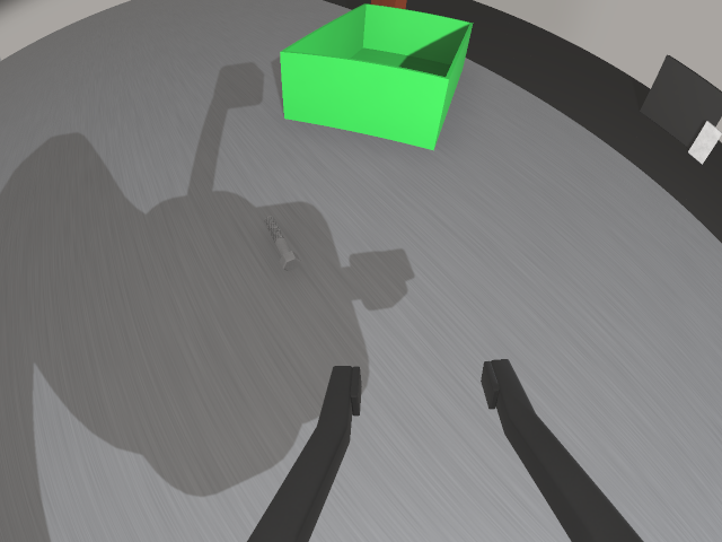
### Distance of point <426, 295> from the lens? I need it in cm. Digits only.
19.7

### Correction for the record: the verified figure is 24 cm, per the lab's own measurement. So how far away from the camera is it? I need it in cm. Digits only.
24

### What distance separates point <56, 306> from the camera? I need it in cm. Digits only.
21.9

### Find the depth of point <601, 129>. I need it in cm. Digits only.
246.1

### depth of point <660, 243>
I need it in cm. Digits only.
28.5

